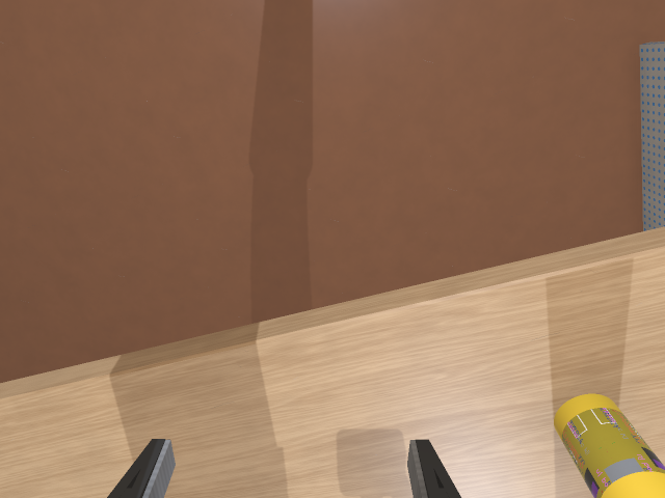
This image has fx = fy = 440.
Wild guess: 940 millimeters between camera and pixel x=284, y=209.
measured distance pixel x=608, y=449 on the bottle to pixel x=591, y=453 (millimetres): 11
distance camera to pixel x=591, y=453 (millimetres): 304
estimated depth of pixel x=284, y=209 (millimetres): 1225
